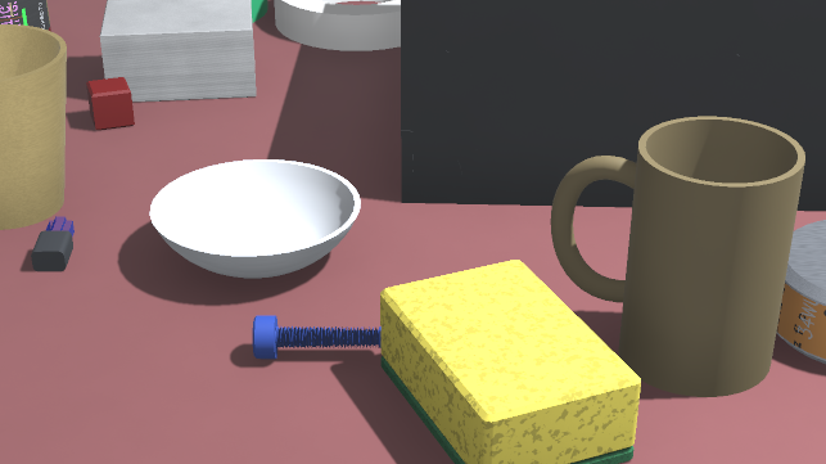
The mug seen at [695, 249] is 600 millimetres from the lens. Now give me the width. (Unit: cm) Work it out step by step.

Depth = 60.0 cm, as given
Edges: (552, 230), (786, 269)
Size in pixels = sqrt((786 - 552)^2 + (269 - 230)^2) = 237 px
Focal length ≈ 1430 px
Real size = depth * size in pixels / focal length = 60.0 * 237 / 1430 = 9.9 cm
